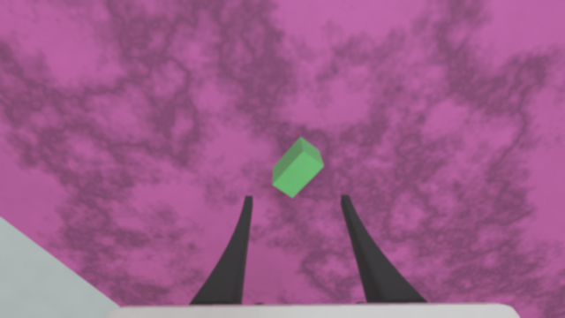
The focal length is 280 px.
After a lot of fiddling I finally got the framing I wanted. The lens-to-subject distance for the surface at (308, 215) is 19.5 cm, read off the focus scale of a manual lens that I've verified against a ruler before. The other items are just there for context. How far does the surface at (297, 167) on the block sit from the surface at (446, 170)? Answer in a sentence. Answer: The straight-line distance between the surface at (297, 167) on the block and the surface at (446, 170) is 10.2 cm.
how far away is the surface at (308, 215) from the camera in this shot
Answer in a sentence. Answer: The surface at (308, 215) sits 19.5 cm from the camera.
